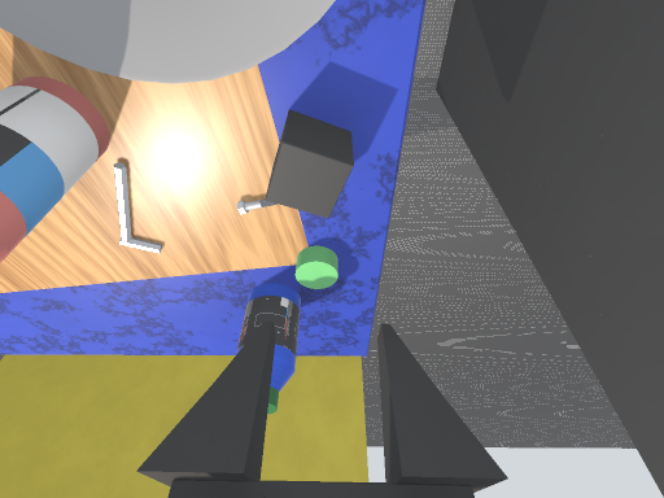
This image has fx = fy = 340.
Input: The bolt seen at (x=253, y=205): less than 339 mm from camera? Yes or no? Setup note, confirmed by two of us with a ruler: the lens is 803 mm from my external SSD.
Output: yes
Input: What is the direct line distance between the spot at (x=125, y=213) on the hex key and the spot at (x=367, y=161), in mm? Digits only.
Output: 188
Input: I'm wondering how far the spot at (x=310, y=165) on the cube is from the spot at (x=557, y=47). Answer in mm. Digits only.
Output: 542
